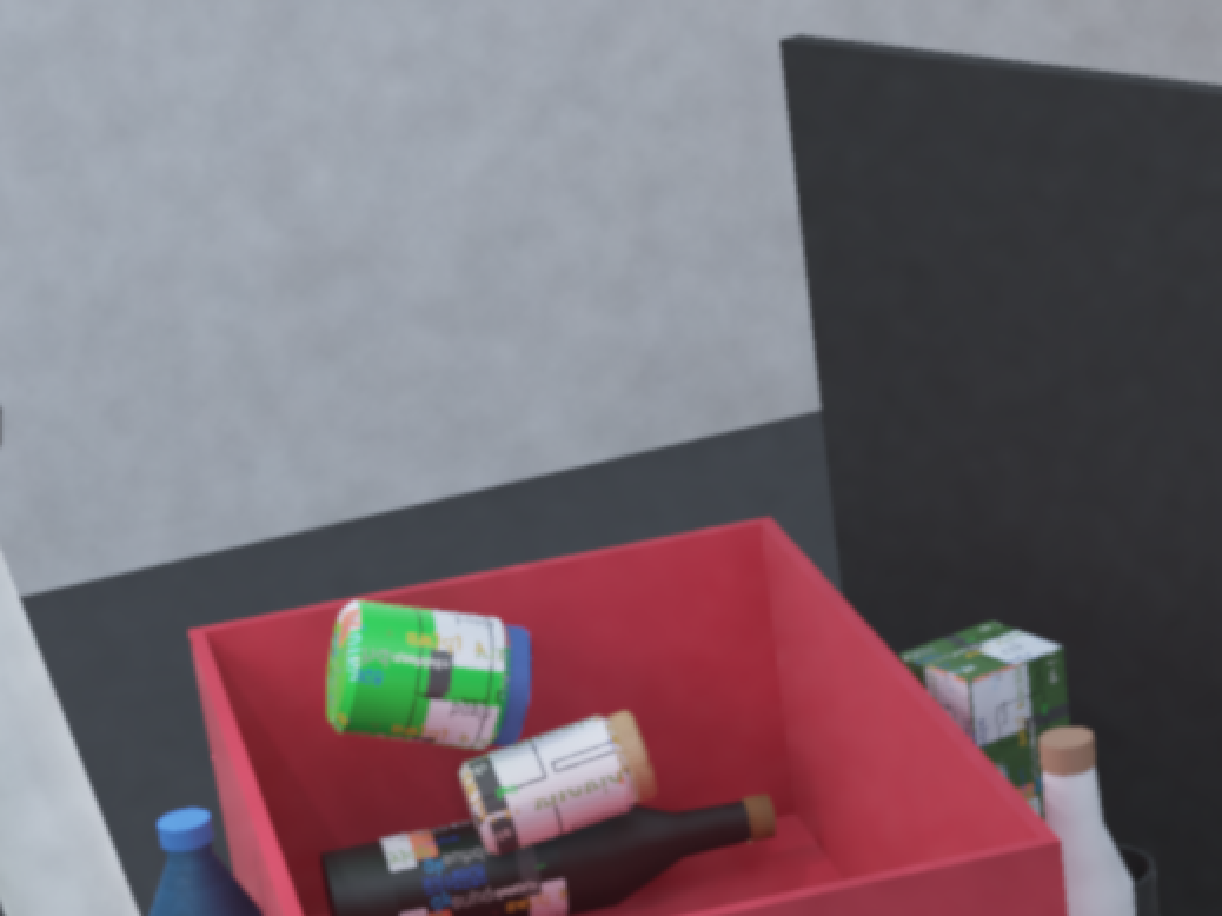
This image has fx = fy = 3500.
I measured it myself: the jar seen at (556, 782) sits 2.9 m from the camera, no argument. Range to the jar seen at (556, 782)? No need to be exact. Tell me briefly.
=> That's given as 2.9 m.
